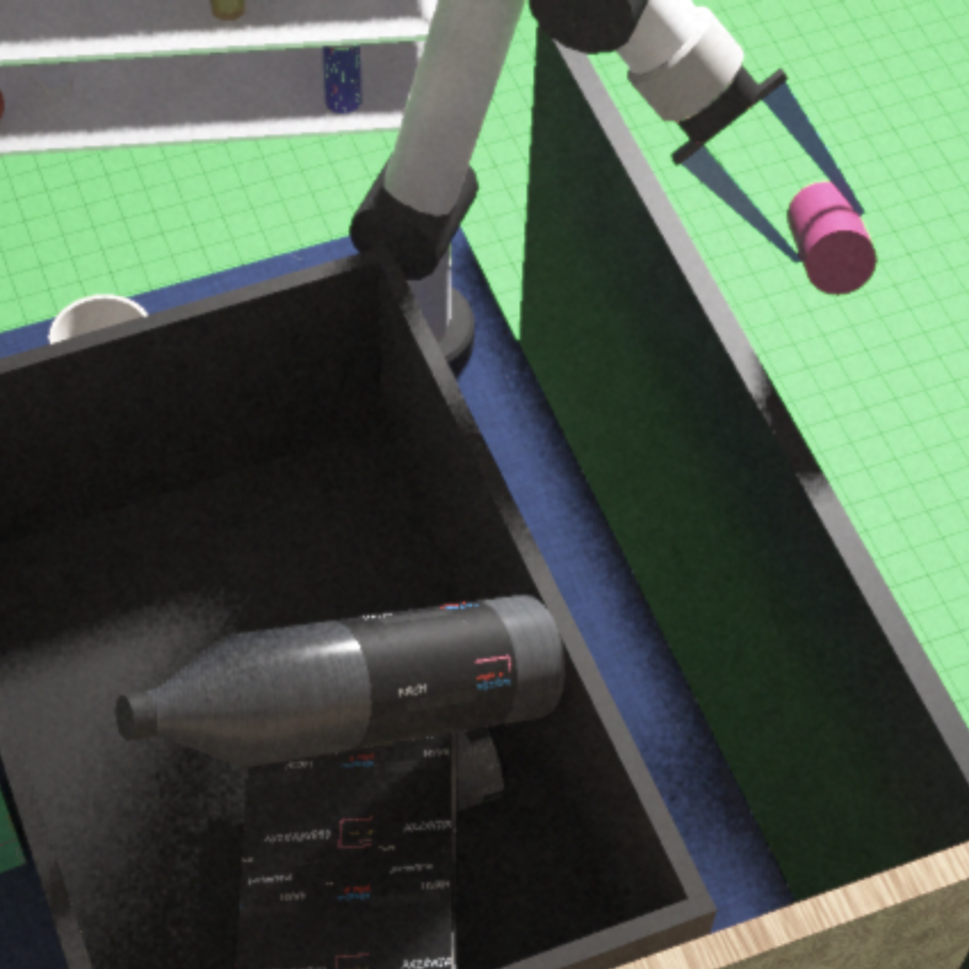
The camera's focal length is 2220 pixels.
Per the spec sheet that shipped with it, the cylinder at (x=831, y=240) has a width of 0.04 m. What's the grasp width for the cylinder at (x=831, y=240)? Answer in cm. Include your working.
True size = 4.0 cm (given)
No estimate is needed, so the answer is 4.0 cm.
